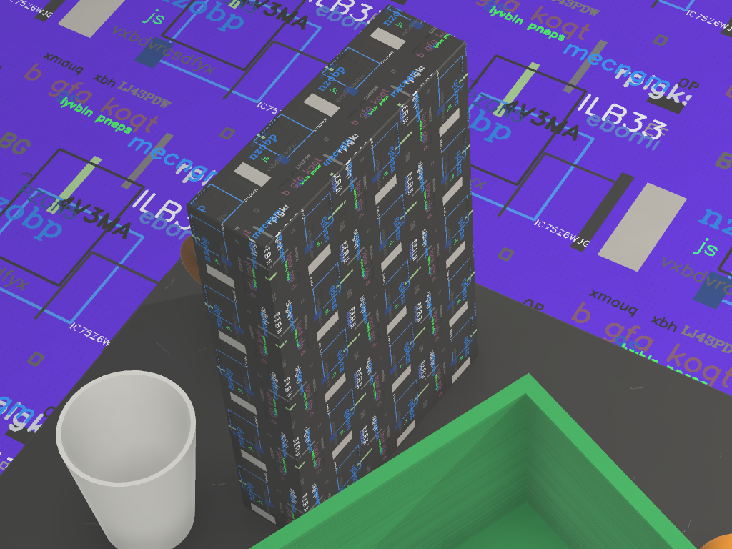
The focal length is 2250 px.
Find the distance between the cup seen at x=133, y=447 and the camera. About 1.398 meters
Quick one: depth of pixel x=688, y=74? About 2.81 meters
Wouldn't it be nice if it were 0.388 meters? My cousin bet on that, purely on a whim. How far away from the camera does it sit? About 2.81 meters
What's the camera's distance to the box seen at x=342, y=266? About 1.238 meters
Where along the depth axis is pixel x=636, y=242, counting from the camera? About 2.65 meters
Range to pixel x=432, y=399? About 1.435 meters
